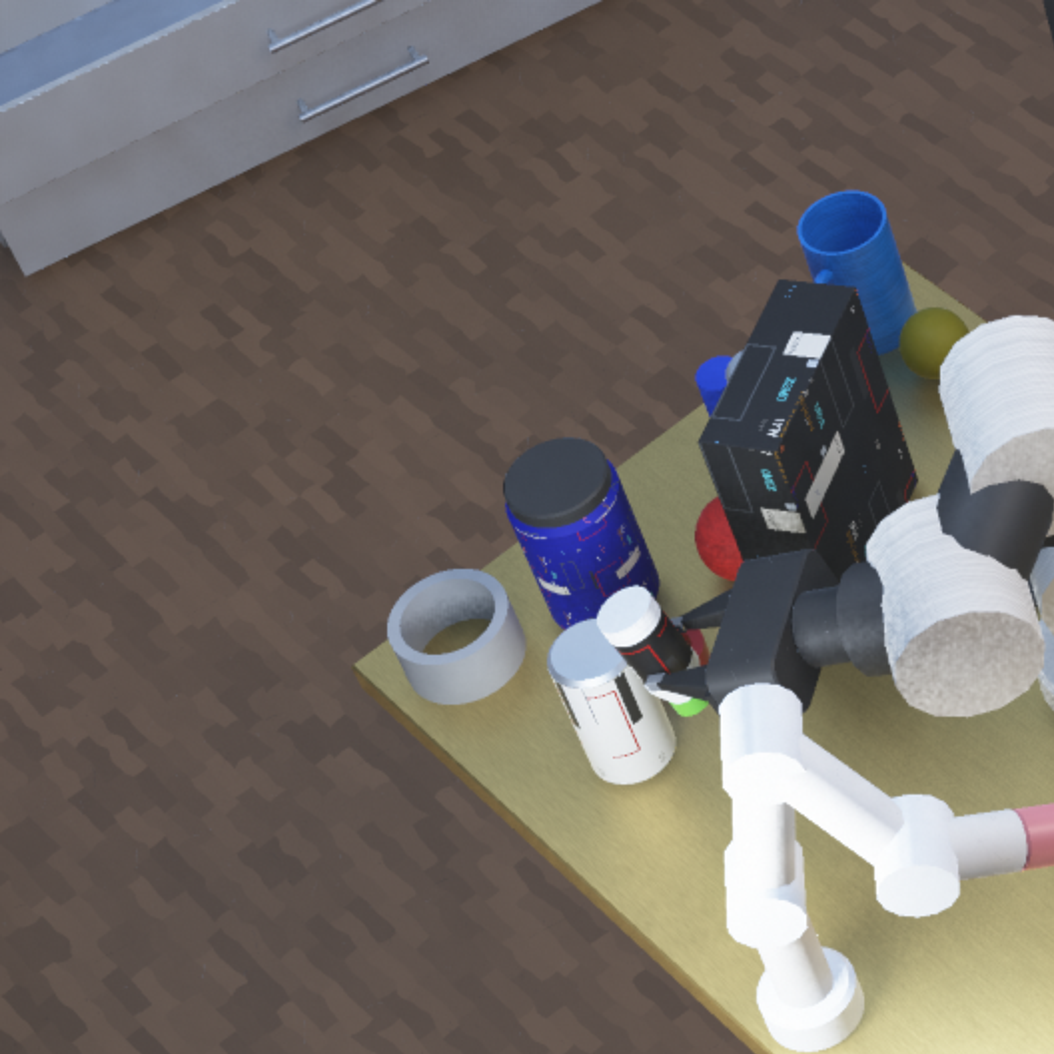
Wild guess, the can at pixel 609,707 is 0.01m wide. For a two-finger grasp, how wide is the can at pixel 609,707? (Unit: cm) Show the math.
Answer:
Distance: about 292.7 cm
Edges: (571, 720), (643, 687)
Size in pixels = sqrt((643 - 571)^2 + (720 - 687)^2) = 79 px
Focal length: about 4030 px
True size = distance * size in pixels / focal length = 292.7 * 79 / 4030 = 5.7 cm
